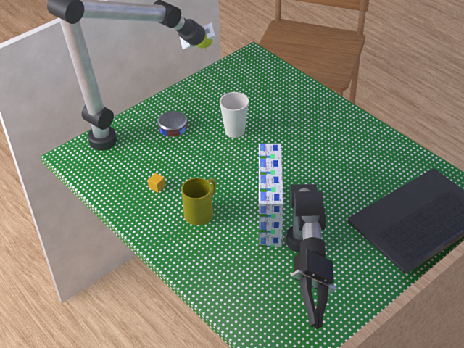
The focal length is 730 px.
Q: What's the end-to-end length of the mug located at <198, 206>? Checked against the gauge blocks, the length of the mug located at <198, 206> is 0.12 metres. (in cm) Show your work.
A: True size ~ 12.0 cm (from the question)
Answer: 12.0 cm
